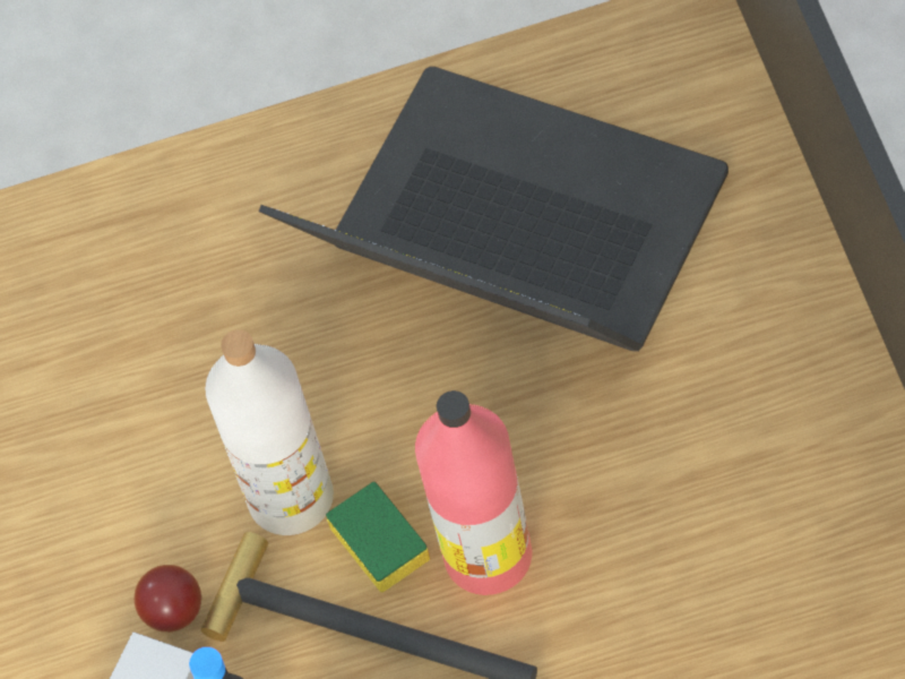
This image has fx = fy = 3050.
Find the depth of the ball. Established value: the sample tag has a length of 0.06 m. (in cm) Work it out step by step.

Actual size ≈ 6.5 cm
Opposite edges: (134, 598), (200, 598)
Size in the image = 200 − 134 = 66 px
Depth = focal length × actual size ÷ size in the image = 3050 × 6.5 ÷ 66 = 300.4 cm
